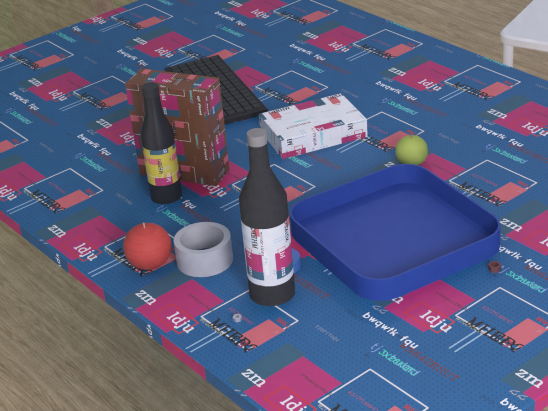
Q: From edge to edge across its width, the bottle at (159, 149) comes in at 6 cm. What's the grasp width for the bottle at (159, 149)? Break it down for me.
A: Real size ≈ 6.0 cm (your figure)
No estimate is needed, so the answer is 6.0 cm.
